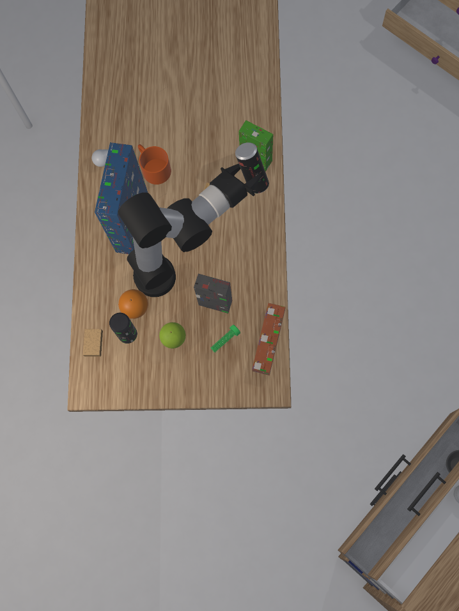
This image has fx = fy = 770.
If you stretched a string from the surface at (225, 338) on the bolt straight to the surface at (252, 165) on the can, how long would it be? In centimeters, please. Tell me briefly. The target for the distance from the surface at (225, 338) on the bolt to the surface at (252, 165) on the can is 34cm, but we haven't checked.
My estimate is 48cm.
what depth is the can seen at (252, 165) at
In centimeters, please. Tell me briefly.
181cm from the camera.
